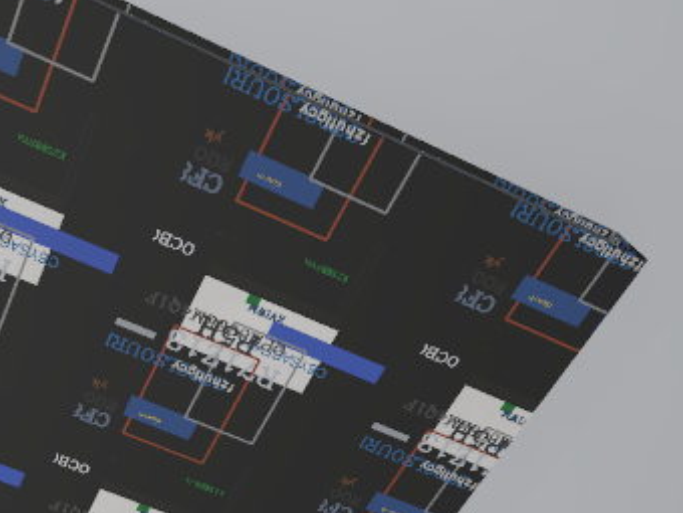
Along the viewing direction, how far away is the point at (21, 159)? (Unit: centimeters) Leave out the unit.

17.1

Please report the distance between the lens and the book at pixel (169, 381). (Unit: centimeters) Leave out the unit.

19.7

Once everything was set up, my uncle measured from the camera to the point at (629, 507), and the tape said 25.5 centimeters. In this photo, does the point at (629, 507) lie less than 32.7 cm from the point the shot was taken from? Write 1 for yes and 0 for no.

1

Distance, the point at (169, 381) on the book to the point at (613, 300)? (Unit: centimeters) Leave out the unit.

11

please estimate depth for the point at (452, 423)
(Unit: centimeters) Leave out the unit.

21.4

